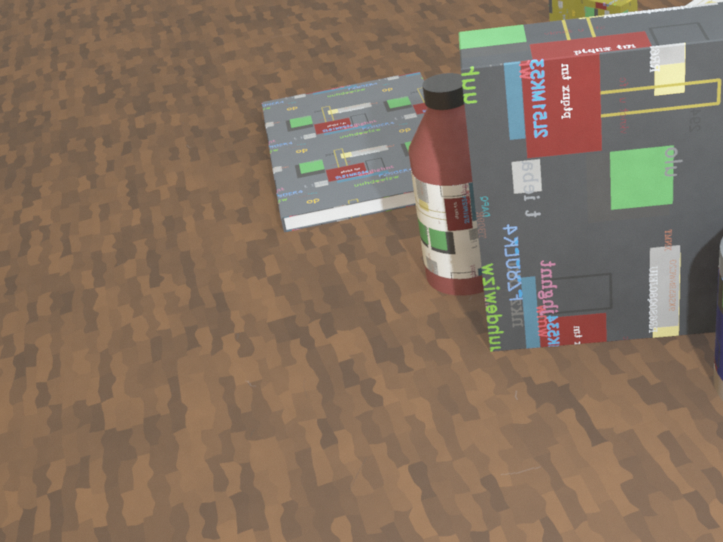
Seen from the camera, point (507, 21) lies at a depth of 118.1 cm.
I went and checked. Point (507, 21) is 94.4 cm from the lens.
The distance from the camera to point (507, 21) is 94.4 cm.
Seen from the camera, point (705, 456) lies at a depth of 47 cm.
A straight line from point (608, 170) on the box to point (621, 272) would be 6 cm long.
